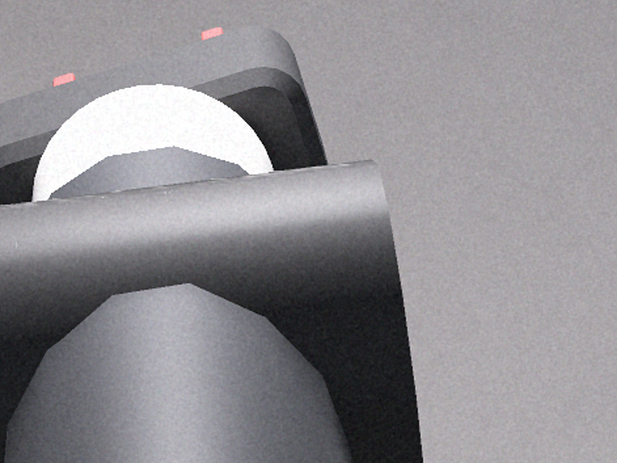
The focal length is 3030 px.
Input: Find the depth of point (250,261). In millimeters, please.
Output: 632 mm.
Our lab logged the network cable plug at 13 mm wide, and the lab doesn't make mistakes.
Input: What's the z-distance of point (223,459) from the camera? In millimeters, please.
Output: 540 mm.
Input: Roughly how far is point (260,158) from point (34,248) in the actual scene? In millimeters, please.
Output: 143 mm.
